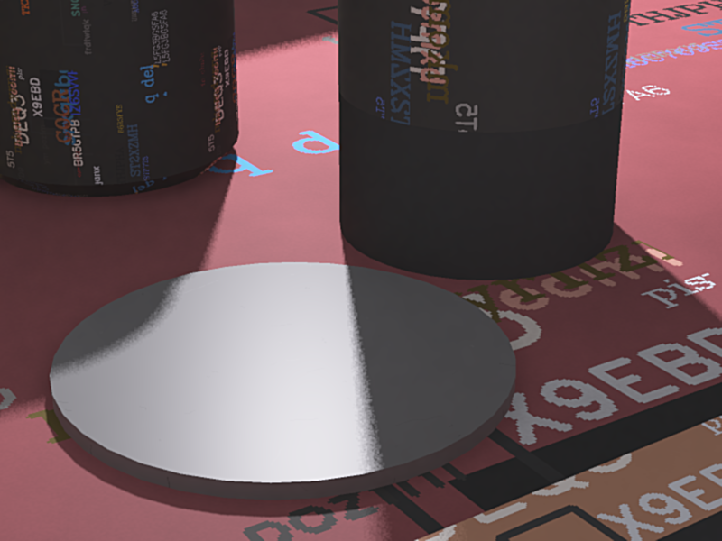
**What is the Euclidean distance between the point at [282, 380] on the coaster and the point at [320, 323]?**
About 2.9 centimetres

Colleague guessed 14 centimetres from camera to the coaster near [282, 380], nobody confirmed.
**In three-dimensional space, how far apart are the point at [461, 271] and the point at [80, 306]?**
About 9.6 centimetres

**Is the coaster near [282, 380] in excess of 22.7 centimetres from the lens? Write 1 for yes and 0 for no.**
1

